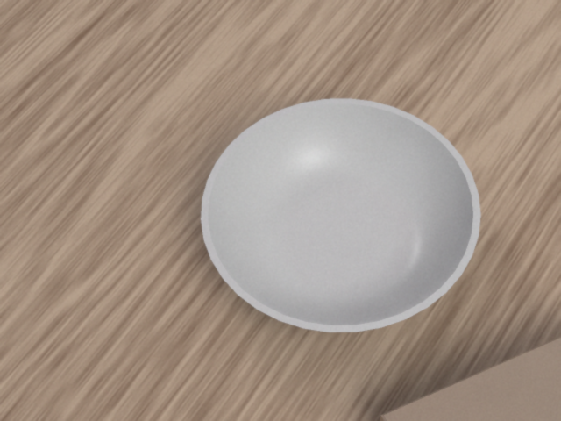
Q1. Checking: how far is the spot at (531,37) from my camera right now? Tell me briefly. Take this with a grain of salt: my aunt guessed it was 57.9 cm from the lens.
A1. Estimated at 51.9 cm.

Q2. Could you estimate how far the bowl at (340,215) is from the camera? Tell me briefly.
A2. Estimated at 46.2 cm.

